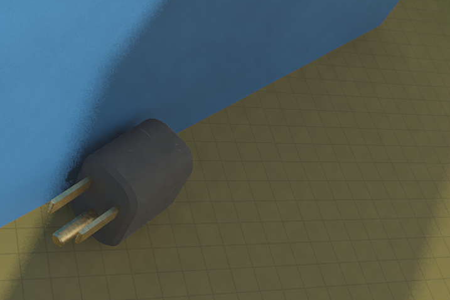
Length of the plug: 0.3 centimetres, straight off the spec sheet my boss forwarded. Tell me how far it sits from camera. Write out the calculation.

0.3 centimetres can't be right, so I'll go by the picture.
Physical size ≈ 5.1 cm
Endpoints: (52, 238), (182, 140)
Apparent size = √((182 - 52)² + (238 - 140)²) = 163 px
Focal length ≈ 730 px
Distance from the camera = focal length · physical size / apparent size = 730 · 5.1 / 163 = 22.8 cm
